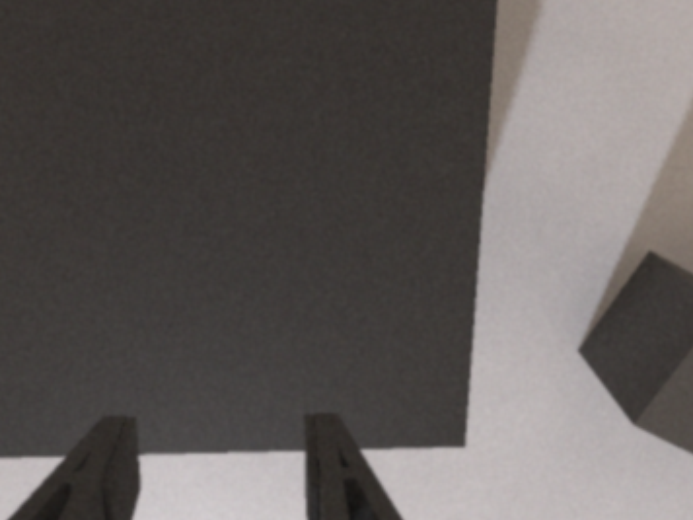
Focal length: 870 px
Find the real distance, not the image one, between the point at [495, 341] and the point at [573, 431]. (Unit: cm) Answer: 4.4
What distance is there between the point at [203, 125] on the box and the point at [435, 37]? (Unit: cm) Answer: 5.4
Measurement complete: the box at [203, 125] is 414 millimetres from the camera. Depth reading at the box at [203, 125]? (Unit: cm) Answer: 41.4
